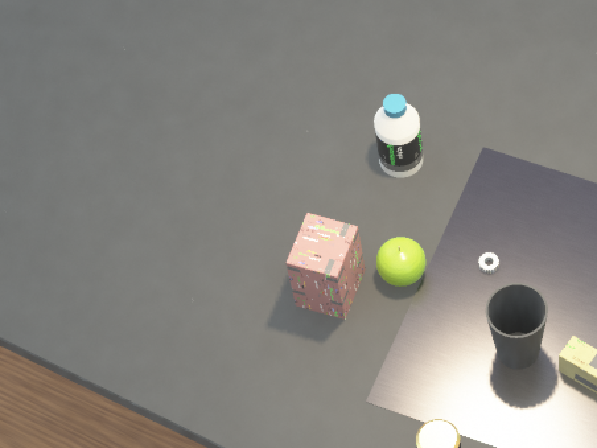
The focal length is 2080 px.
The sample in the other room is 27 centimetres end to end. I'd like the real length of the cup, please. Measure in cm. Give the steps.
Depth ~ 263.7 cm
Edge pixels: (517, 283), (517, 369)
Span in pixels = 369 - 283 = 86 px
Actual span = depth * span in pixels / focal length = 263.7 * 86 / 2080 = 10.9 cm
